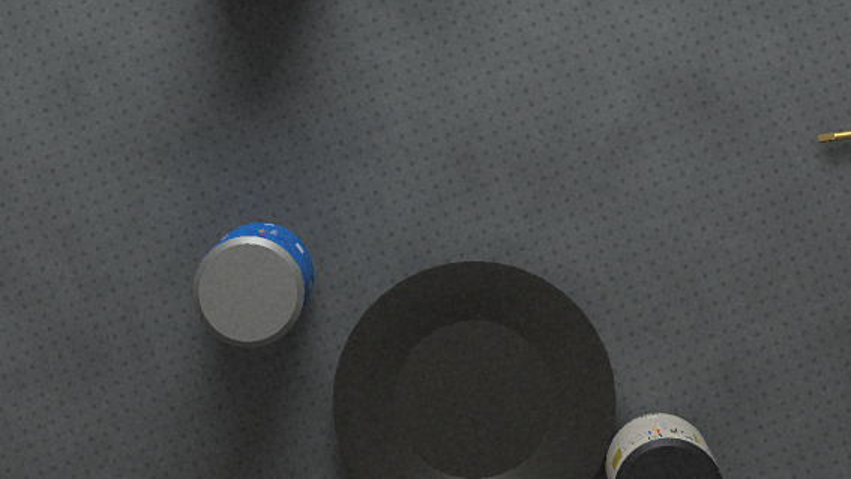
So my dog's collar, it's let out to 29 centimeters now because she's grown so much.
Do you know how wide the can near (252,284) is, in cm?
I'd say 6 centimeters.
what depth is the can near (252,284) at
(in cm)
Around 199 centimeters.
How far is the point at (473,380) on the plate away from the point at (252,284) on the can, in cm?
Around 19 centimeters.
